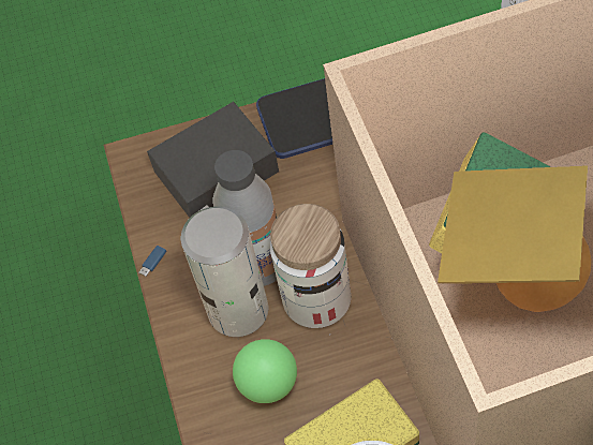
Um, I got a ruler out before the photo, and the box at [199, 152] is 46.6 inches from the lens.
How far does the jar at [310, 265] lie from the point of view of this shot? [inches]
39.7 inches.
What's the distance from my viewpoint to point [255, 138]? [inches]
46.7 inches from the camera.
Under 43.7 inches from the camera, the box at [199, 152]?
no
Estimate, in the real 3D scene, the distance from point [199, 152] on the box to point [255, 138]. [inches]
Straight line: 2.3 inches.
